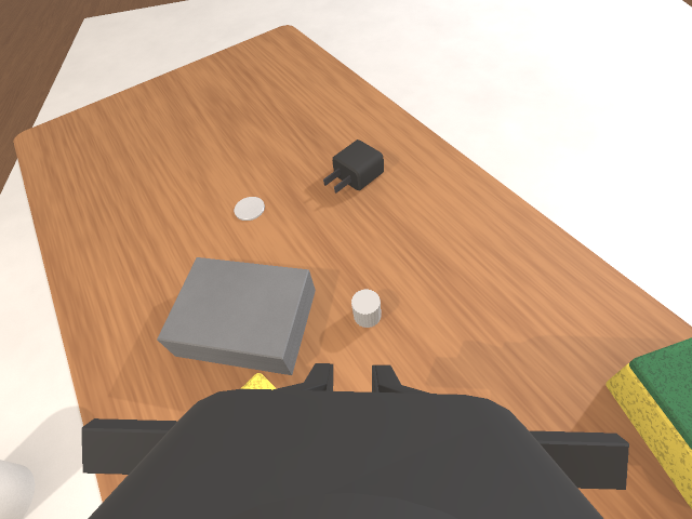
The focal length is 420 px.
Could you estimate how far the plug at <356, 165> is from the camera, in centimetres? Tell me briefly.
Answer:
It's roughly 32.8 centimeters from the lens.
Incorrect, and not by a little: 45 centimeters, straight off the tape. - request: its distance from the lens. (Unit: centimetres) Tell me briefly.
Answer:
The stated value is 45 centimeters.
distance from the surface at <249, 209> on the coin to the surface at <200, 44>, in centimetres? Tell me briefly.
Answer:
It comes to 40.9 centimeters.
